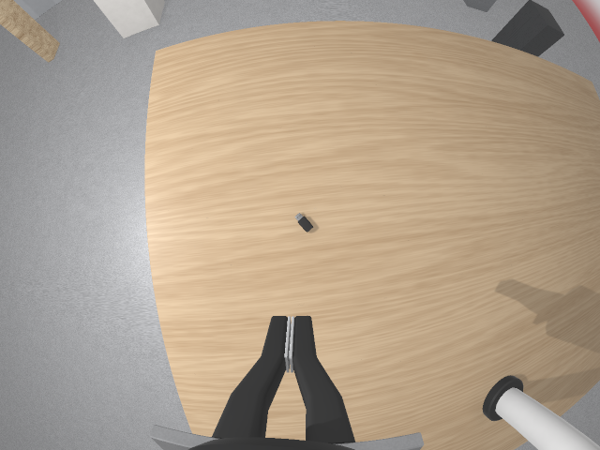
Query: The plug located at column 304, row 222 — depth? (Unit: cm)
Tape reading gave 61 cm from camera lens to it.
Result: 61 centimetres
